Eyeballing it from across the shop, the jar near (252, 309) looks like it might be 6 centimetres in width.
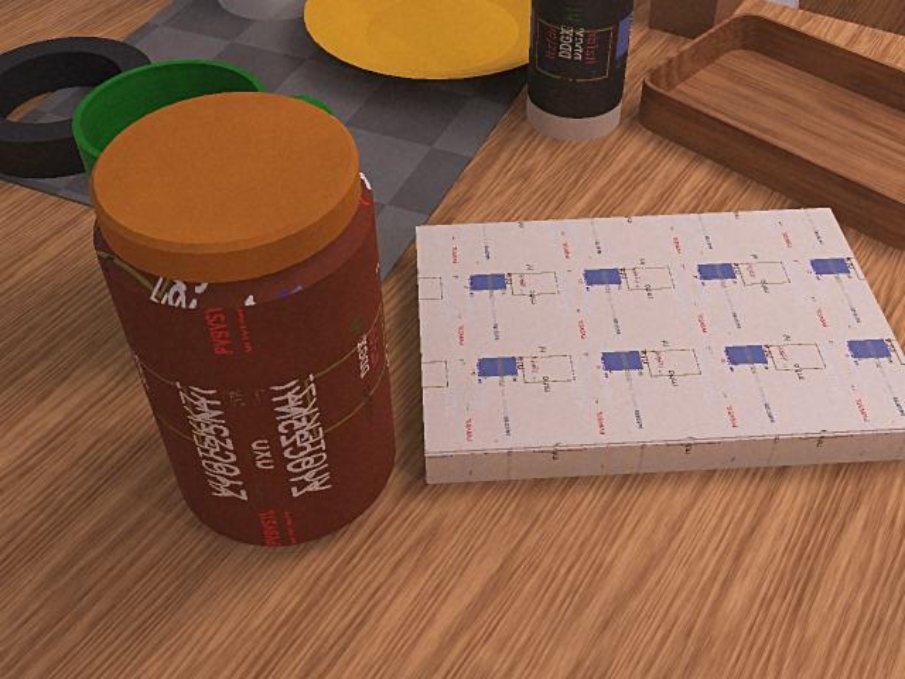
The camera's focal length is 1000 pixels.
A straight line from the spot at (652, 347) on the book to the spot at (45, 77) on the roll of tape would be 41 centimetres long.
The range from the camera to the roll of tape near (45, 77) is 61 centimetres.
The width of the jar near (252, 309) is 8 centimetres.
